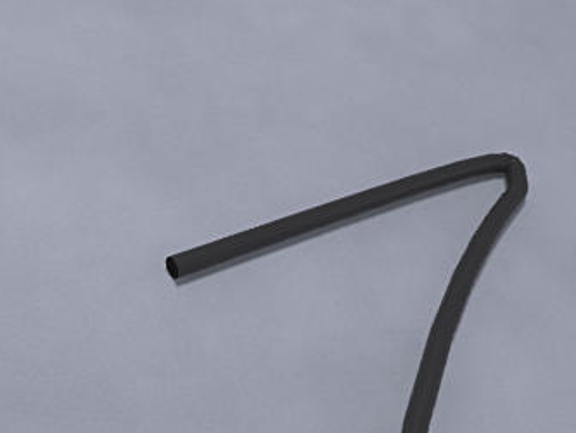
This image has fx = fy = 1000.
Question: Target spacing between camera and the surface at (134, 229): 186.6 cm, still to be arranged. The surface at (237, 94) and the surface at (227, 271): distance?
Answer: 6 cm

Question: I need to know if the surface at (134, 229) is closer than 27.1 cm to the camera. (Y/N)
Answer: Y

